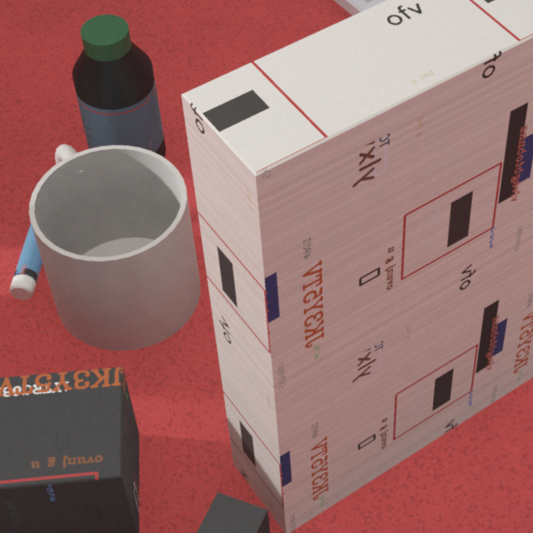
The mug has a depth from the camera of 0.8 m.
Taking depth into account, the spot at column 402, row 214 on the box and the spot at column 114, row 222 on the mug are 0.31 m apart.
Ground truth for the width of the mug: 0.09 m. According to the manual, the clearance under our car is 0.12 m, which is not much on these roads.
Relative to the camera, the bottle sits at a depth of 0.82 m.
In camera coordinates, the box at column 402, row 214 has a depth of 0.56 m.
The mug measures 0.09 m across.
